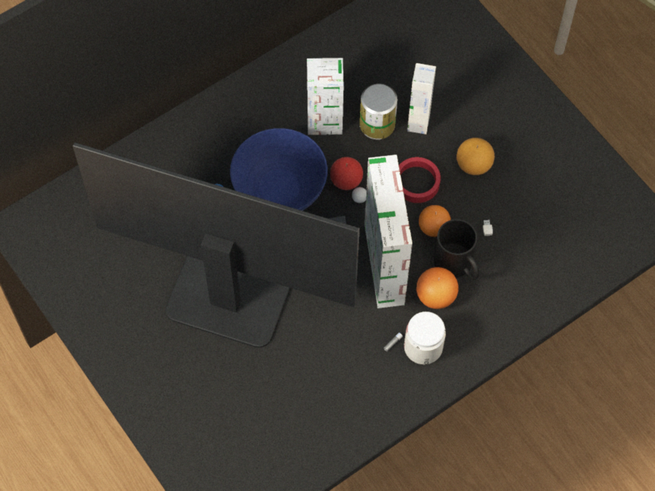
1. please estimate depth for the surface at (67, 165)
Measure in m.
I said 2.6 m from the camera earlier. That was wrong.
3.22
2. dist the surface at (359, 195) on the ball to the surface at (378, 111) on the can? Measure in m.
0.17
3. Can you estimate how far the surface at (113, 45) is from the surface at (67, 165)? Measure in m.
0.36
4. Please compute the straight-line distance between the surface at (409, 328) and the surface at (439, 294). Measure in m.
0.11
